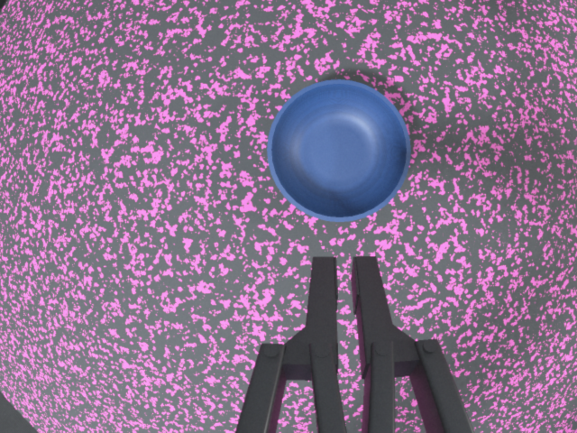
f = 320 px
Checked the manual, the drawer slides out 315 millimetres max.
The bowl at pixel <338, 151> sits 227 millimetres from the camera.
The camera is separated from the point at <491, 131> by 217 millimetres.
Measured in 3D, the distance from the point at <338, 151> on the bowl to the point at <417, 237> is 89 millimetres.
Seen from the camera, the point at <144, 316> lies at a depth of 262 millimetres.
